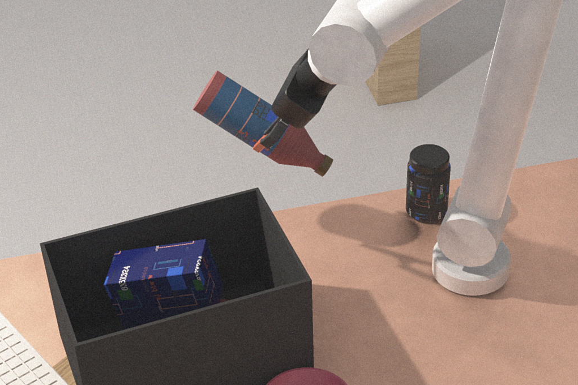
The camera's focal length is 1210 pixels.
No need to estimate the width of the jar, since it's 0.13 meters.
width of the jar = 0.13 meters
